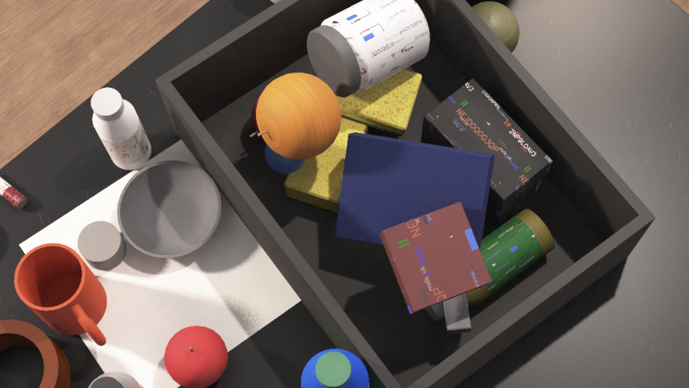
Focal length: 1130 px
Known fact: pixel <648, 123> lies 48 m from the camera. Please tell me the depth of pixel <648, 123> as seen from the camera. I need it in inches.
48 m can't be right. It looks like about 48 inches.

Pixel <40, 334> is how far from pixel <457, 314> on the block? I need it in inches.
About 16 inches

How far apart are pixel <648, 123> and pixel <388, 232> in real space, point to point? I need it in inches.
About 14 inches

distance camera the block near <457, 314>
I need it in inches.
About 43 inches

